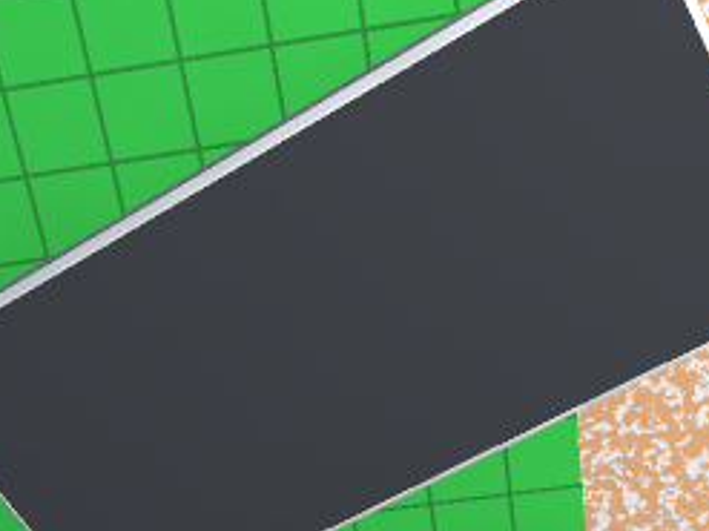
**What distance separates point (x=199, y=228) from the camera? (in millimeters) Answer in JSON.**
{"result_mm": 203}

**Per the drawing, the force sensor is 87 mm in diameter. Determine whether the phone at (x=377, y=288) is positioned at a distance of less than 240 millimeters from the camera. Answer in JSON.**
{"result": true}

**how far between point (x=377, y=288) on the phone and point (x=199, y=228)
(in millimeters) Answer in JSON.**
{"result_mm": 34}

